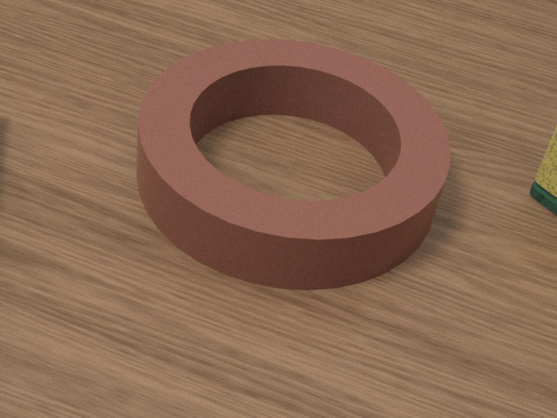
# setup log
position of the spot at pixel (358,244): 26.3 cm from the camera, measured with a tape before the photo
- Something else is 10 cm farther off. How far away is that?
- 36.3 cm.
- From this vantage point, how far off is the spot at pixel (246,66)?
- Approx. 31.1 cm.
